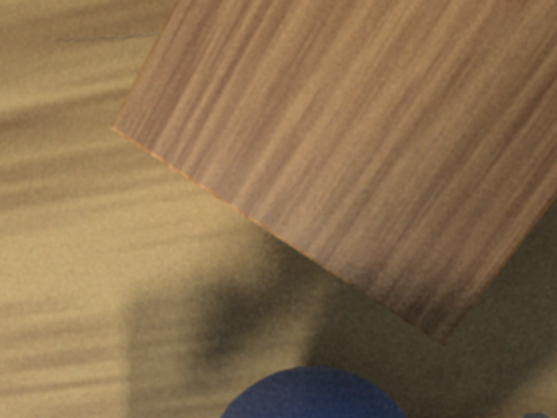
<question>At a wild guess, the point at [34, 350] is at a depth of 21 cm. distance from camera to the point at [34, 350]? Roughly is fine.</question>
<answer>The depth is 17 cm.</answer>
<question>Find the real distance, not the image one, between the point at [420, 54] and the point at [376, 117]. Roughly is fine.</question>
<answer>Around 1 cm.</answer>
